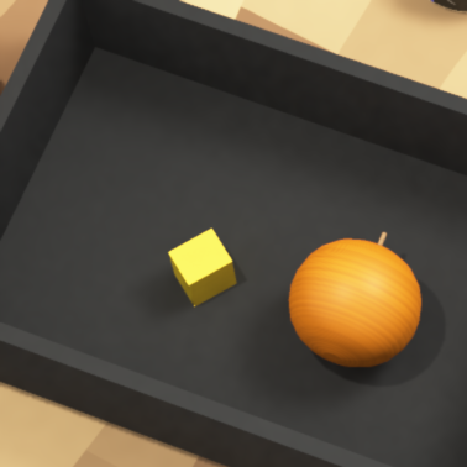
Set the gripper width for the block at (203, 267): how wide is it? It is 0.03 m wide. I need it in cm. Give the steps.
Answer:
Actual size = 3.0 cm (given)
Answer: 3.0 cm
